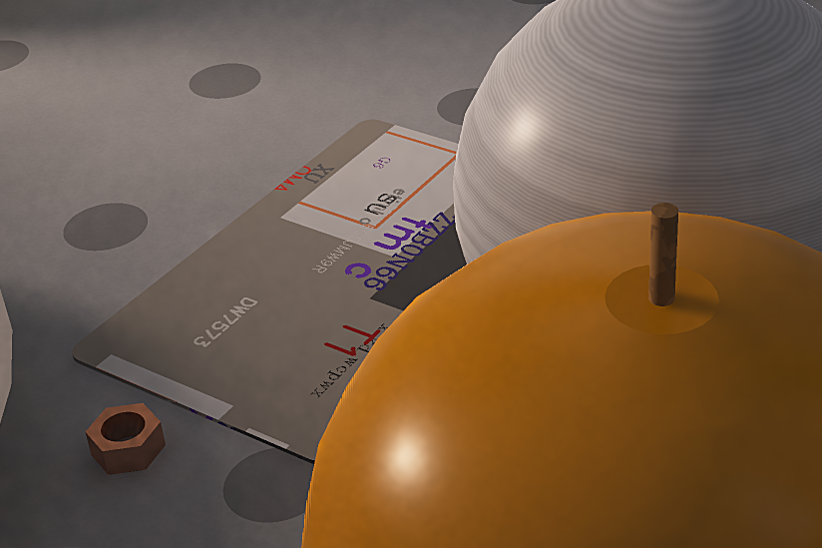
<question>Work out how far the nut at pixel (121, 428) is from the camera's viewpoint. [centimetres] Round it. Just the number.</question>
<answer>23</answer>
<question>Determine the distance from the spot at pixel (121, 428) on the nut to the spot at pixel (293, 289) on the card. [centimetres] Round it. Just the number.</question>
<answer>4</answer>
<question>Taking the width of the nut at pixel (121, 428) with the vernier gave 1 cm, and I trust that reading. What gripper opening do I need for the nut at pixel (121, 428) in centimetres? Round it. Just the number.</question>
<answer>1</answer>
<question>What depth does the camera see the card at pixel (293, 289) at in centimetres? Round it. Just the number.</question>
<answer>24</answer>
